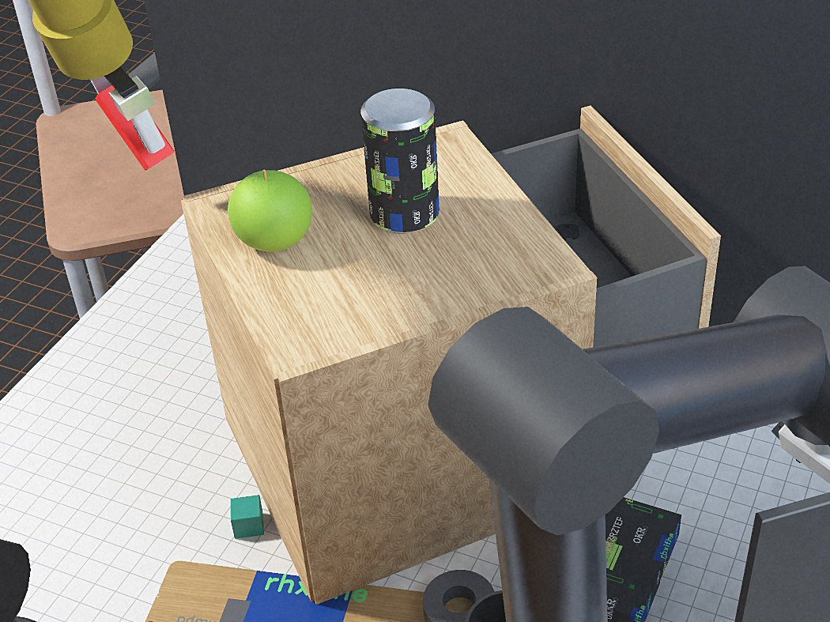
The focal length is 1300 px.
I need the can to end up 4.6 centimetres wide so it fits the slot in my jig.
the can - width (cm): 6.4
